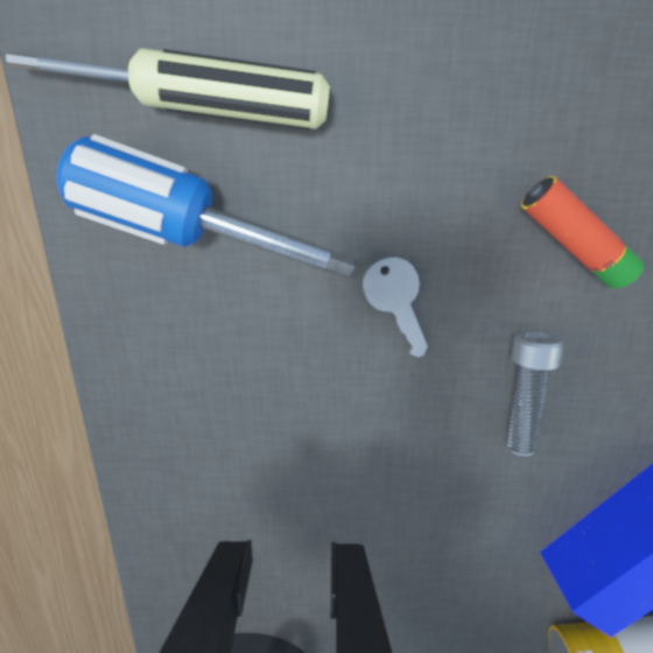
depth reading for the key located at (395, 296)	17.8 cm
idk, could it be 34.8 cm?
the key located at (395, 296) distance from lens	17.8 cm
